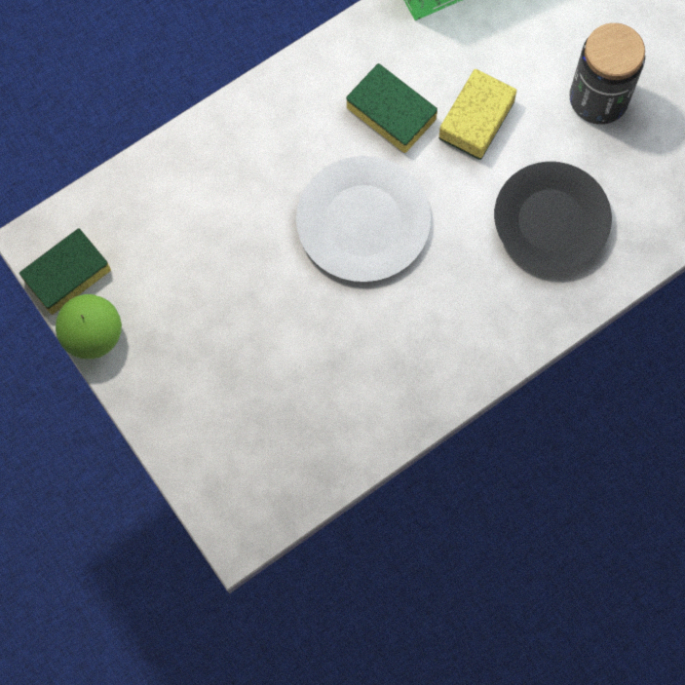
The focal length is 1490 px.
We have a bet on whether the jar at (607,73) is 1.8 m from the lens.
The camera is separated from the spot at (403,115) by 2 m.
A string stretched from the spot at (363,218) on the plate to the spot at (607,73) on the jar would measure 0.4 m.
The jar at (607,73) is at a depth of 1.9 m.
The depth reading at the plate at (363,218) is 2 m.
